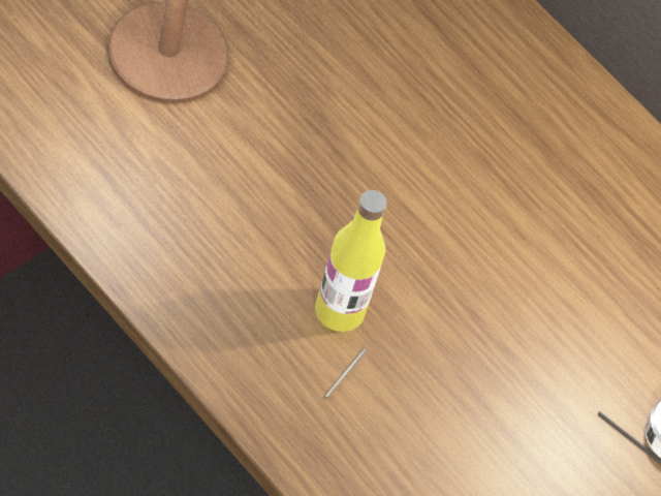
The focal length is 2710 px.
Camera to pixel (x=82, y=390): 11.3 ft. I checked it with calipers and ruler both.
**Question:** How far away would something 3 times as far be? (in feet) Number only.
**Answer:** 33.9

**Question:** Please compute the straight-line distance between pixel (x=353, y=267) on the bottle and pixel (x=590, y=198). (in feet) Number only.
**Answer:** 1.1

